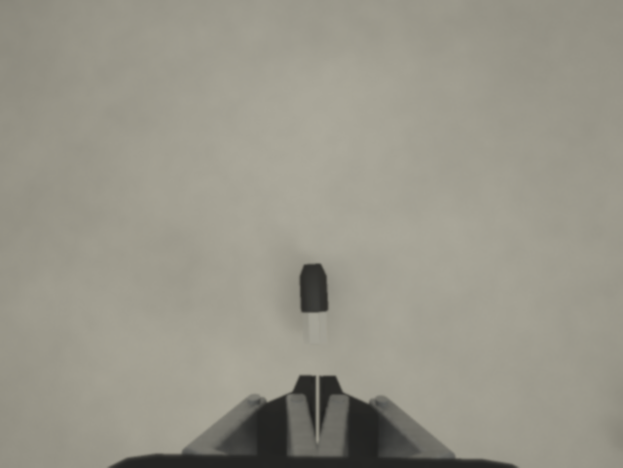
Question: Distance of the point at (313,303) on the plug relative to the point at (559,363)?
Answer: 117 mm.

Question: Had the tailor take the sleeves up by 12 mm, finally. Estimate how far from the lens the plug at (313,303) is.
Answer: 159 mm.

